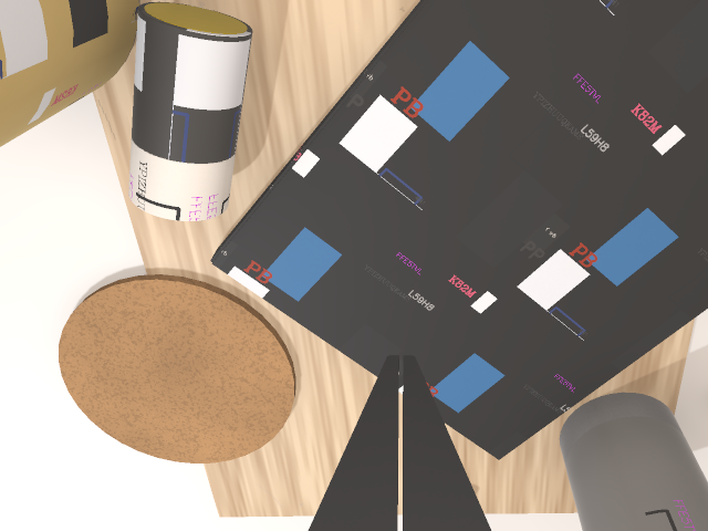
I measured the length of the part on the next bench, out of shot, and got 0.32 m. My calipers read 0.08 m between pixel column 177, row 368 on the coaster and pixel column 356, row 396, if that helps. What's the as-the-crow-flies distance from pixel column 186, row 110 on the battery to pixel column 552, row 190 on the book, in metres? About 0.12 m
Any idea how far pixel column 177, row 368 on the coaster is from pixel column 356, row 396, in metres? 0.08 m
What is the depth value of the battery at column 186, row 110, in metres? About 0.19 m
